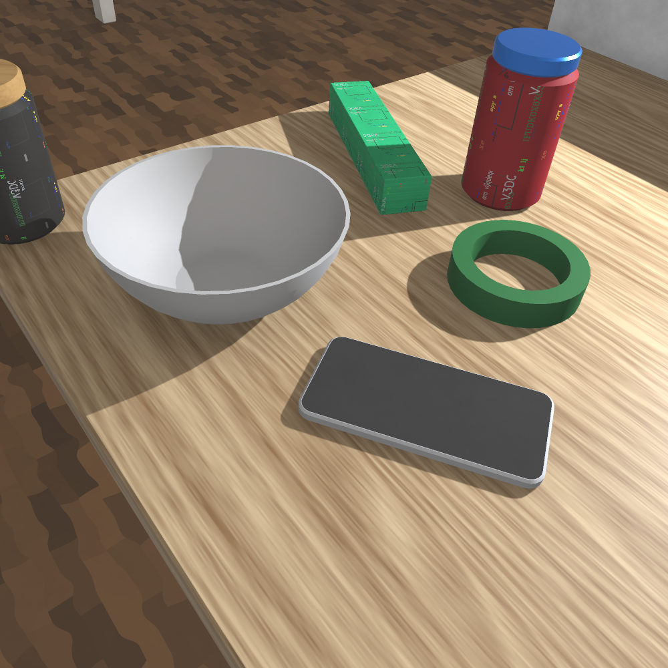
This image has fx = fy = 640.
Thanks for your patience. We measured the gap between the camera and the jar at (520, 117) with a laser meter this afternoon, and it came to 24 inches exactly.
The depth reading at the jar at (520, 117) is 24 inches.
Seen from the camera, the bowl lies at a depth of 24.2 inches.
